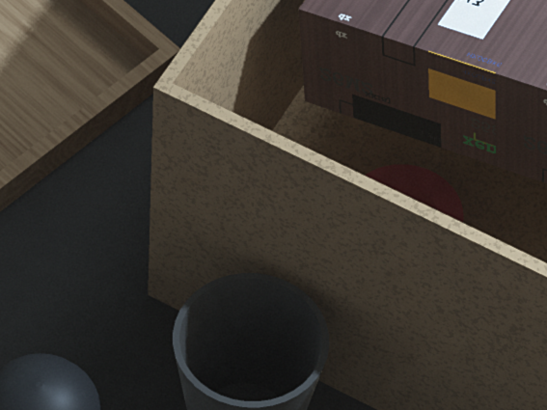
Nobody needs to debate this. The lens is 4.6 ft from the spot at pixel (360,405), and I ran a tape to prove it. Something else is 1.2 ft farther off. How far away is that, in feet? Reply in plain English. It works out to 5.8 ft.
